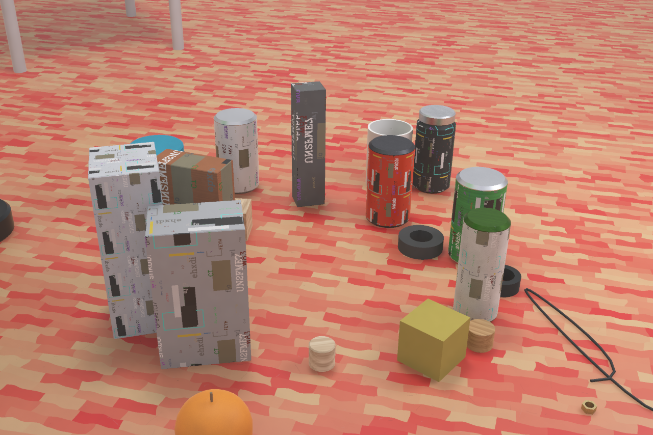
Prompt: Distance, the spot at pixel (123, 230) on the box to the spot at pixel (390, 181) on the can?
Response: The distance is about 0.402 m.

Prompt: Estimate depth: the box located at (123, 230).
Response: Roughly 0.792 m.

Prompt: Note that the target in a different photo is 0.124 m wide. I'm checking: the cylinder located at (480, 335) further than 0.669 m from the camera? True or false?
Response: True.

